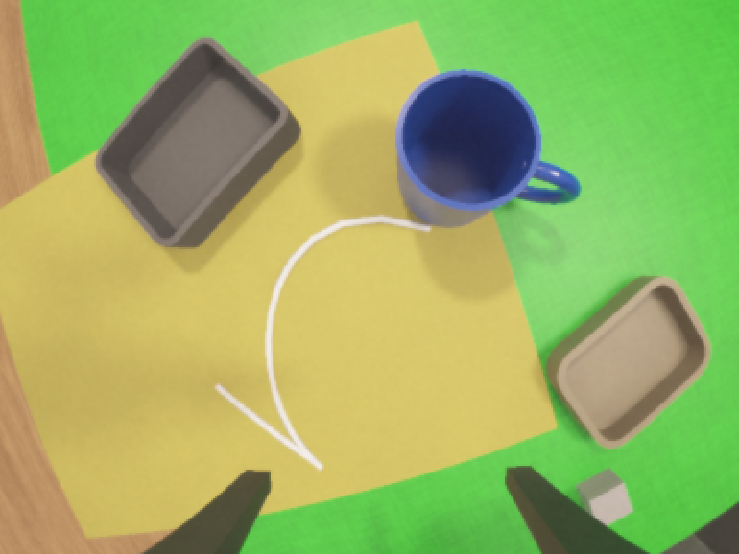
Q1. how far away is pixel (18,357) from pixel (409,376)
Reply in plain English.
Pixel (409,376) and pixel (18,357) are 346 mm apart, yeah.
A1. From what you told me, 346 mm.

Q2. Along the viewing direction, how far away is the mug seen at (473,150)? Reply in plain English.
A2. 306 mm from the camera.

